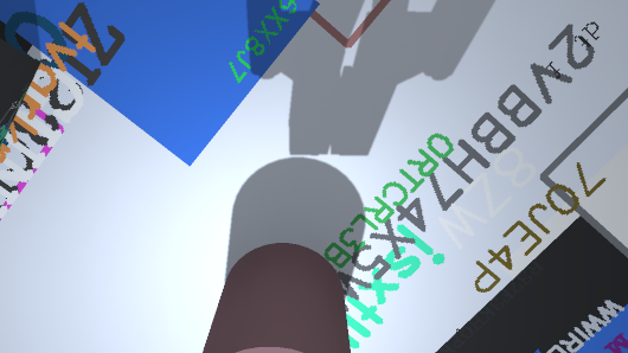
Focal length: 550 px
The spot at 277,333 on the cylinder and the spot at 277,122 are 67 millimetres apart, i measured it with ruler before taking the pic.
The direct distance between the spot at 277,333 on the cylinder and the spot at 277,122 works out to 67 millimetres.
